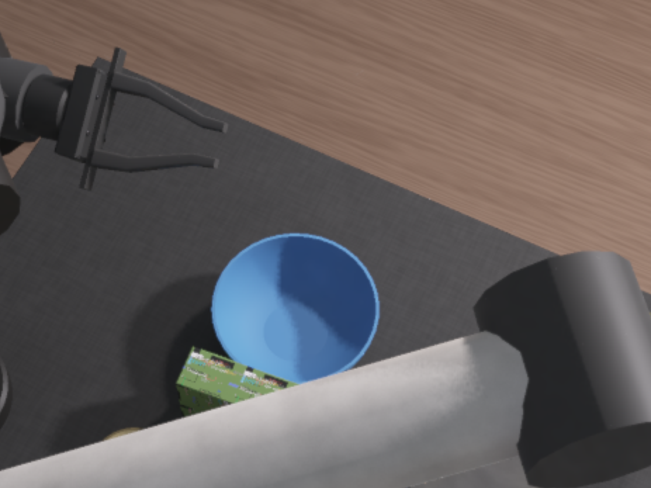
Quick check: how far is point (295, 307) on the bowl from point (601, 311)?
Somewhere around 615mm.
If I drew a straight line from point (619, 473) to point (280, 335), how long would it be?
My estimate is 570mm.
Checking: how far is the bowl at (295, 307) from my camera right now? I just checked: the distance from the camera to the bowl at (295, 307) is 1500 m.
1500 m can't be right. It looks like about 1465mm.
